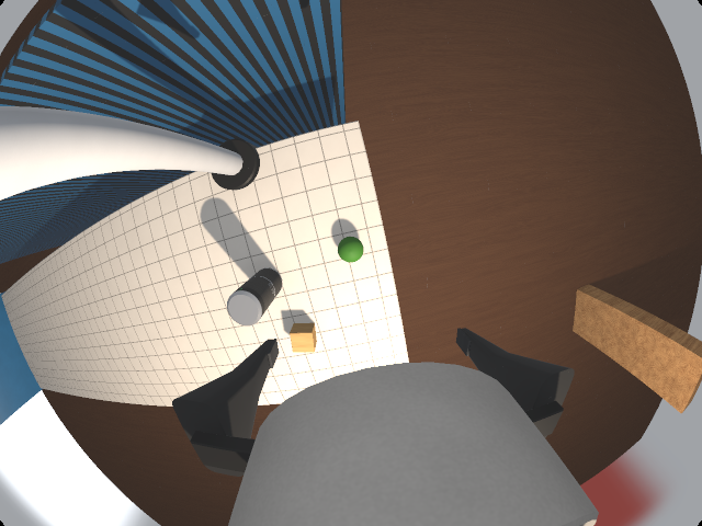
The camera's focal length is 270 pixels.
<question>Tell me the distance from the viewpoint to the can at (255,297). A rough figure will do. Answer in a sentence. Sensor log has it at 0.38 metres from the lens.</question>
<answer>The depth is 0.38 metres.</answer>
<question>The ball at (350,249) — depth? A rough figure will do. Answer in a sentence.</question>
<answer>That's 0.46 metres.</answer>
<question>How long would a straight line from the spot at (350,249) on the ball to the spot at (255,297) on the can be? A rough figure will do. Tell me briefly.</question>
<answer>Straight line: 0.18 metres.</answer>
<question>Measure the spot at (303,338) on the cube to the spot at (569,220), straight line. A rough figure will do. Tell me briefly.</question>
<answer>Straight line: 1.73 metres.</answer>
